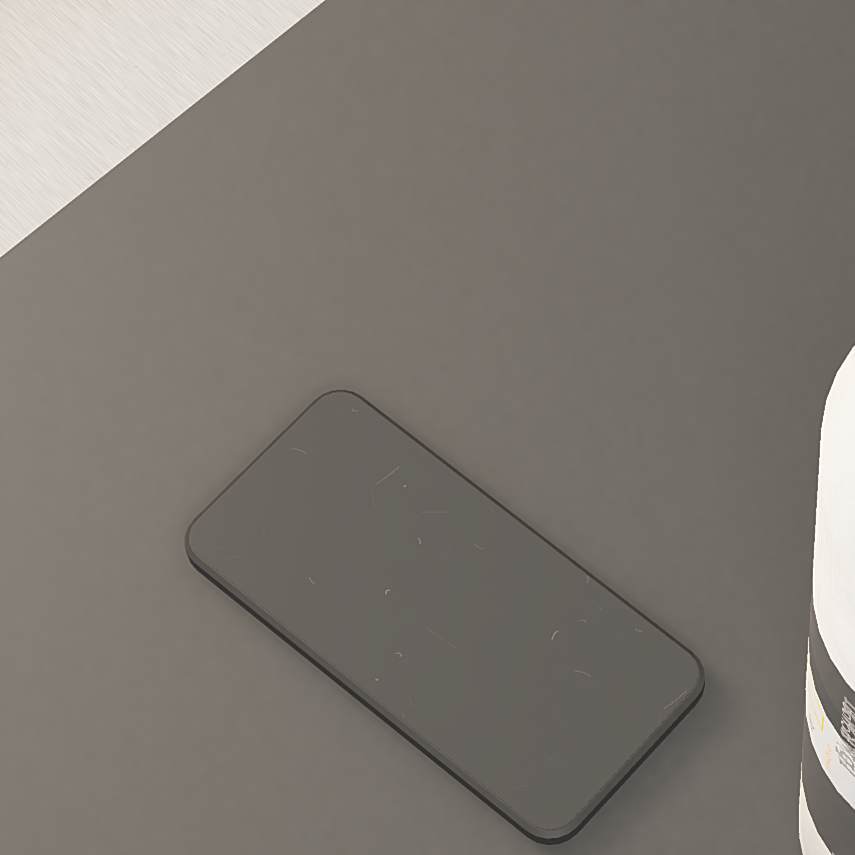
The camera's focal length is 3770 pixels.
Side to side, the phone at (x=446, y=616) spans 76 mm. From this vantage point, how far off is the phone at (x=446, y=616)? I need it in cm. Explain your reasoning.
Actual size ≈ 7.6 cm (your figure)
Opposite edges: (367, 708), (520, 518)
Apparent size = √((520 - 367)² + (708 - 518)²) = 244 px
Depth = focal length × actual size / apparent size = 3770 × 7.6 / 244 = 117.4 cm
